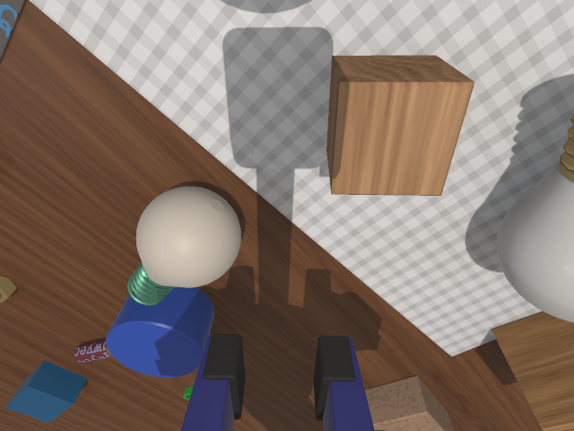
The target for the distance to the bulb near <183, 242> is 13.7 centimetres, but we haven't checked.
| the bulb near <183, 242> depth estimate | 11.2 centimetres |
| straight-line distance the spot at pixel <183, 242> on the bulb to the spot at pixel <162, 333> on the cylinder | 6.4 centimetres |
